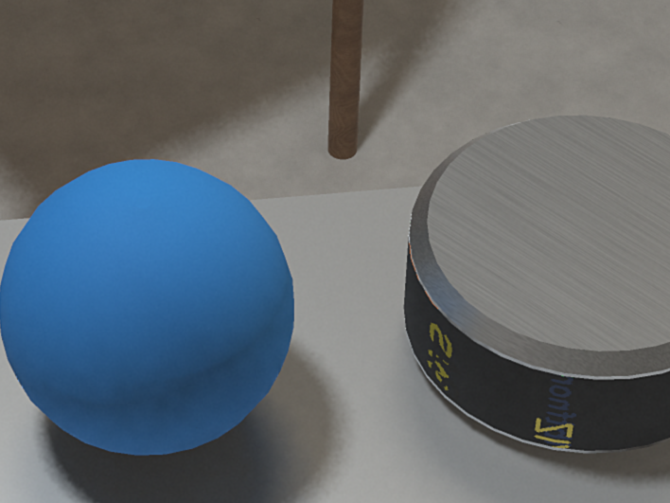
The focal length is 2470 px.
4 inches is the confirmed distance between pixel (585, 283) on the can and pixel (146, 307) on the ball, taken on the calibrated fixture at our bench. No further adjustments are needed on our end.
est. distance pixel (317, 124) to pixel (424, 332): 68 inches
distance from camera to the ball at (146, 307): 20 inches
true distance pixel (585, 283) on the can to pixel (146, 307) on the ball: 4 inches
